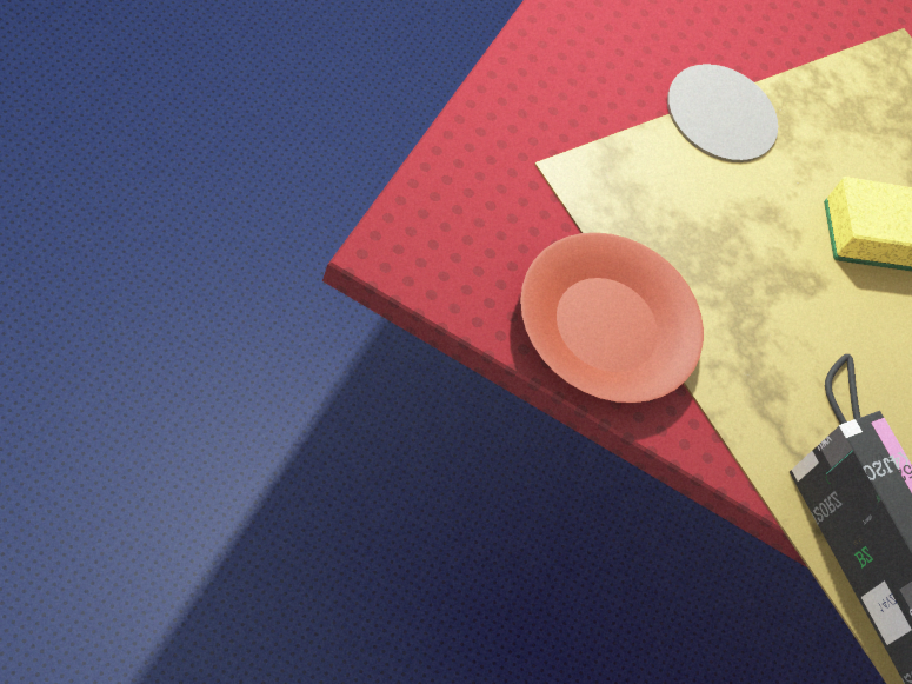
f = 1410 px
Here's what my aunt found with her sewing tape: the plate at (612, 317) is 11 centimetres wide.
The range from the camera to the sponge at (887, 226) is 89.8 centimetres.
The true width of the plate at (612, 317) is 11 centimetres.
